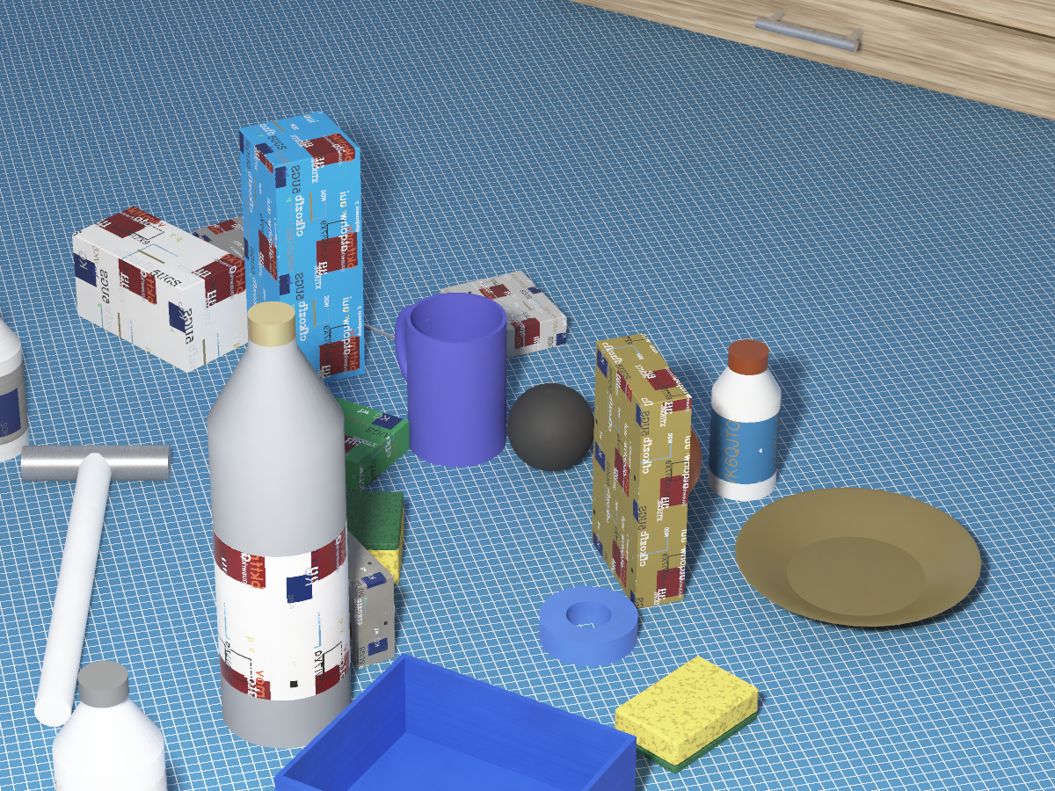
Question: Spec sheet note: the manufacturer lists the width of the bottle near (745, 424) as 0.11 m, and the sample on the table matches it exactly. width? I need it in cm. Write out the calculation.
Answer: Physical span = 11.0 cm, as given
No estimate is needed, so the answer is 11.0 cm.
